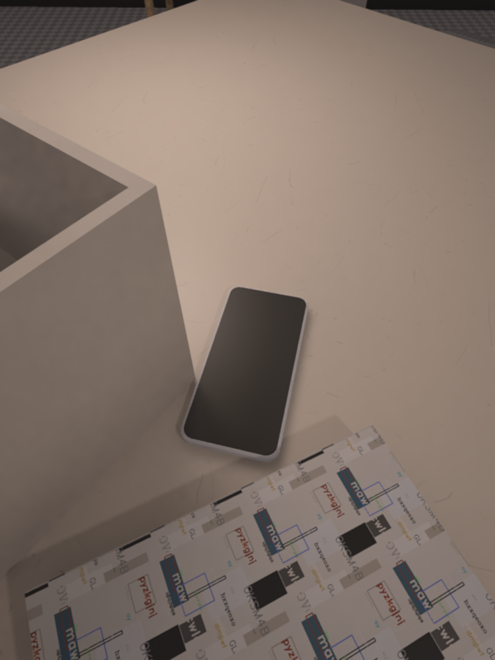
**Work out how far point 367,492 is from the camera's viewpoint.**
24.3 cm.

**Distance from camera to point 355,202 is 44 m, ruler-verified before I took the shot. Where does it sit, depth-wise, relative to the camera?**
44 m can't be right. It looks like about 44.4 cm.

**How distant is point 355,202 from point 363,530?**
32.5 cm.

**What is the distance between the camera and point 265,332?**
33.7 cm.

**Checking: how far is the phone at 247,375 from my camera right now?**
31.5 cm.

